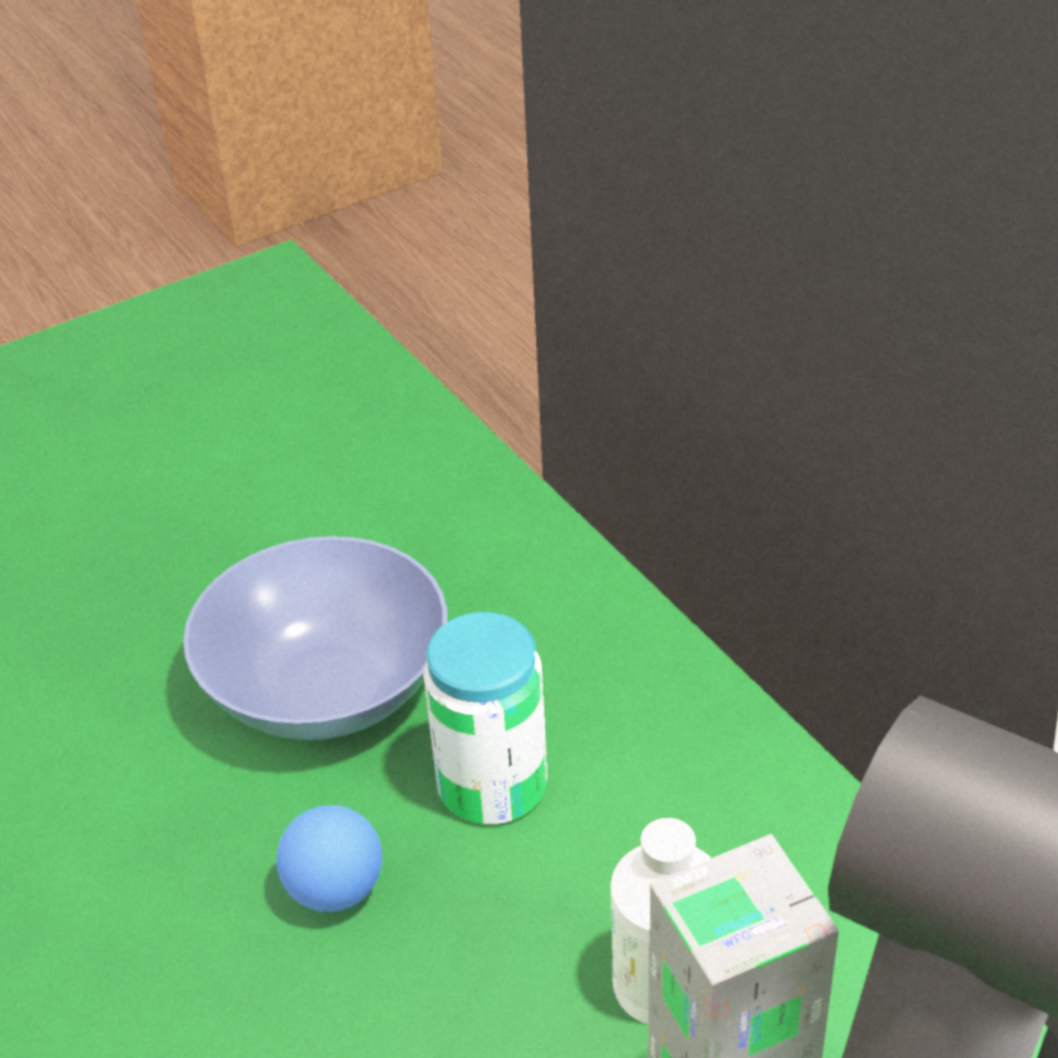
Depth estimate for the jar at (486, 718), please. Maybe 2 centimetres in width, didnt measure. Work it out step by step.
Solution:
Actual span ≈ 7.3 cm
Endpoints: (429, 723), (543, 713)
Span in the image = √((543 - 429)² + (723 - 713)²) = 114 px
Focal length ≈ 1750 px
Distance = focal length × actual span / span in the image = 1750 × 7.3 / 114 = 112.1 cm
